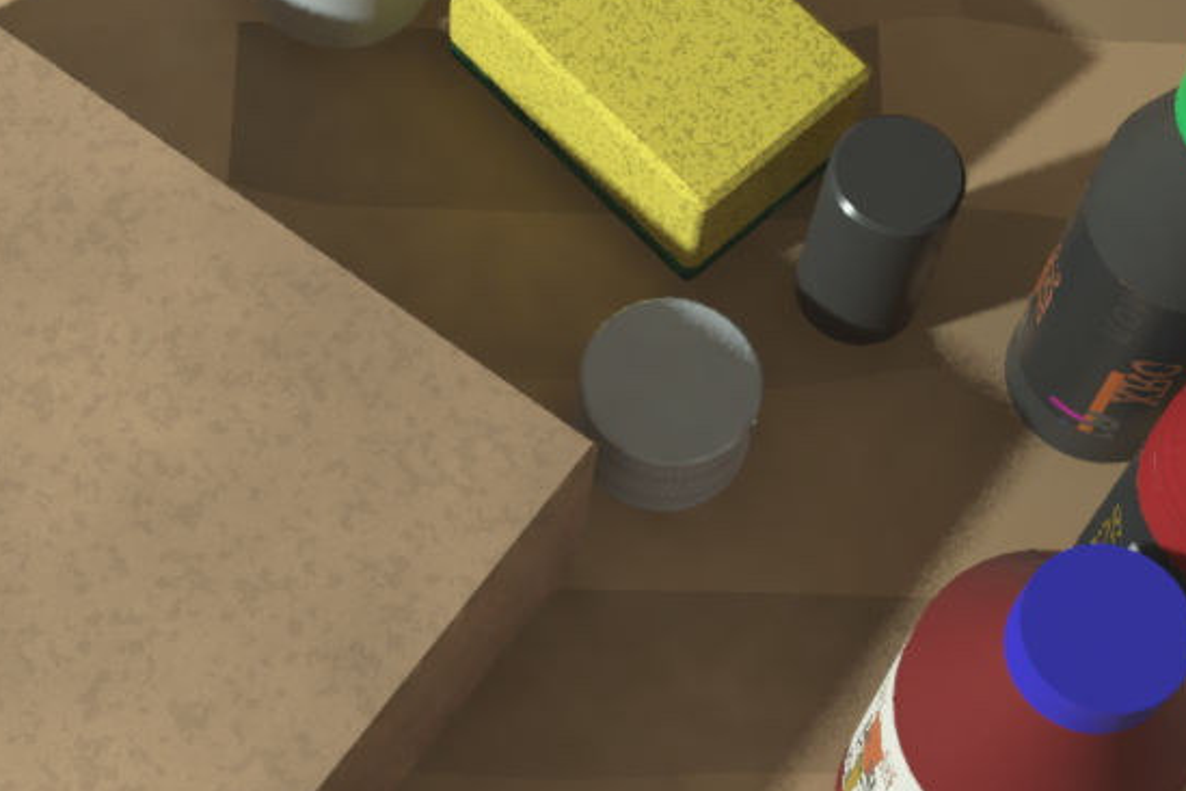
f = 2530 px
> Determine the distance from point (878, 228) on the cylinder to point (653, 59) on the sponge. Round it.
7 cm
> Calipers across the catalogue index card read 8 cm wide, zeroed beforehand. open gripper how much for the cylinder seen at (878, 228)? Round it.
3 cm
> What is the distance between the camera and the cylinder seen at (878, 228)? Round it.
54 cm
